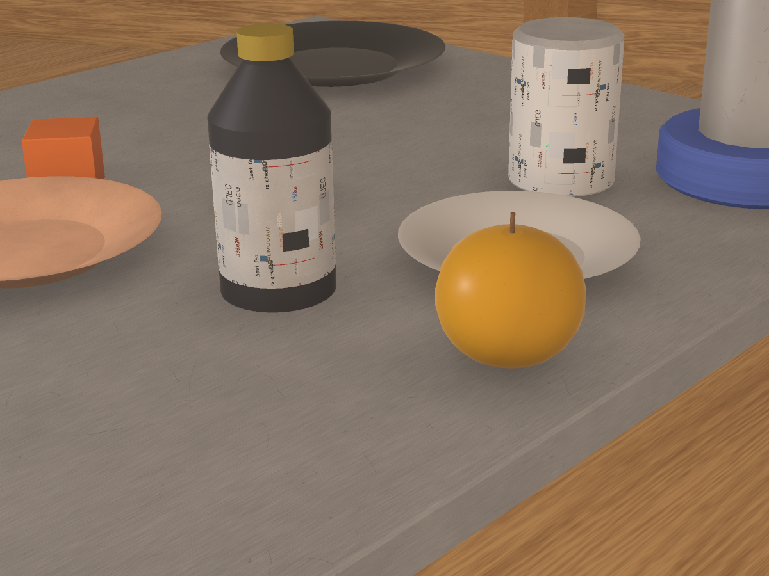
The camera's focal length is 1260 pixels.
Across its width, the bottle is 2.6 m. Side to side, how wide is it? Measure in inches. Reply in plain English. About 2.6 in, going by the photo. Is 2.6 m a typo?
